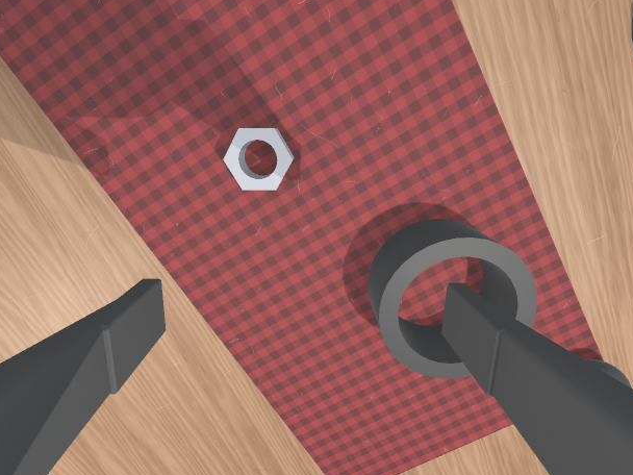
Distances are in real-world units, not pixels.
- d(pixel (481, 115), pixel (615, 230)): 5.4 inches.
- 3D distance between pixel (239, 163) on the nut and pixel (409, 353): 6.6 inches.
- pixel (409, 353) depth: 9.1 inches.
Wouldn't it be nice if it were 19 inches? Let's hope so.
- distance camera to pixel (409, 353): 9.1 inches.
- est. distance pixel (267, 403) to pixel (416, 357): 5.7 inches.
